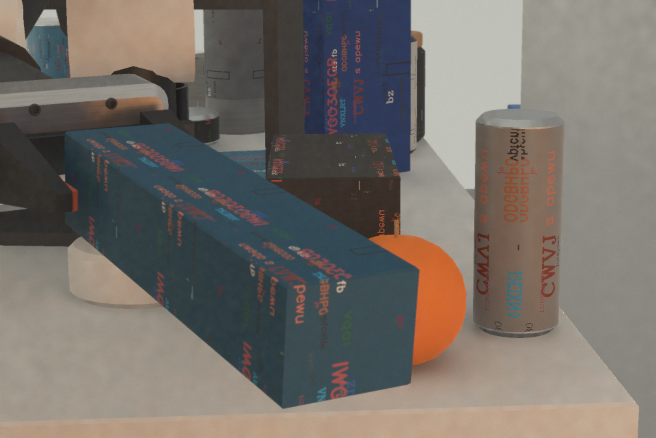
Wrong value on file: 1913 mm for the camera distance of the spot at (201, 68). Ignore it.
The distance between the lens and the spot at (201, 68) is 1731 mm.
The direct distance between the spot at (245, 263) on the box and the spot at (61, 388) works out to 387 mm.
